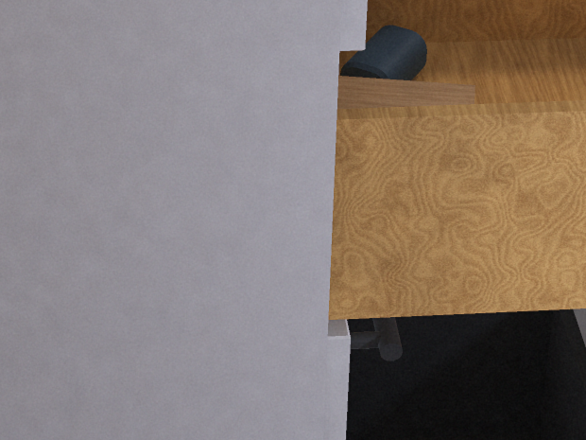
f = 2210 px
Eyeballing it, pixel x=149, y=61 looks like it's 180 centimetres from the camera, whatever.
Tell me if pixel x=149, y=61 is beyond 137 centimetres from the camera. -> nope
